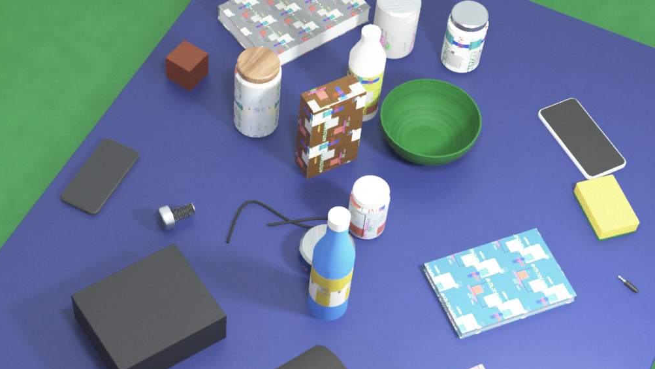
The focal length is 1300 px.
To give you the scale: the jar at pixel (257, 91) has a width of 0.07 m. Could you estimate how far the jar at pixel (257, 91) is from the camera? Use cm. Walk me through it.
Physical size ≈ 7.0 cm (given)
Opposite edges: (234, 91), (279, 92)
Apparent size = √((279 − 234)² + (92 − 91)²) = 45 px
Distance = focal length × physical size ÷ apparent size = 1300 × 7.0 ÷ 45 = 202.2 cm
